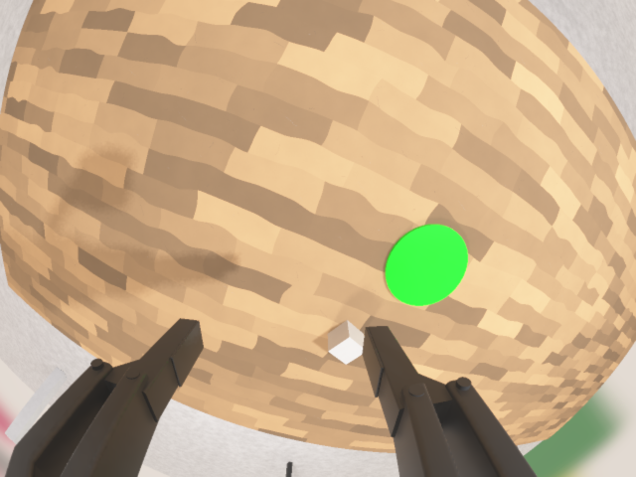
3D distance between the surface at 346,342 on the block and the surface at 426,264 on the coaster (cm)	11
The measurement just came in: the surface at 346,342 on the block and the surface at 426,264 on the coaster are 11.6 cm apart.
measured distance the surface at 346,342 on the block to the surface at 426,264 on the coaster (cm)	11.6
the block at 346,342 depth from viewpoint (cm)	26.7
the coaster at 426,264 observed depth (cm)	26.3
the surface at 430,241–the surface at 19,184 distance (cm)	59
